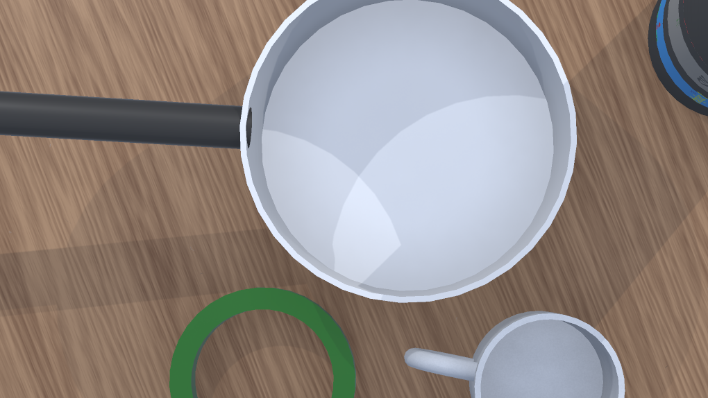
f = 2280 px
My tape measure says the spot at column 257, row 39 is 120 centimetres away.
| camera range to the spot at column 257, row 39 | 120 centimetres |
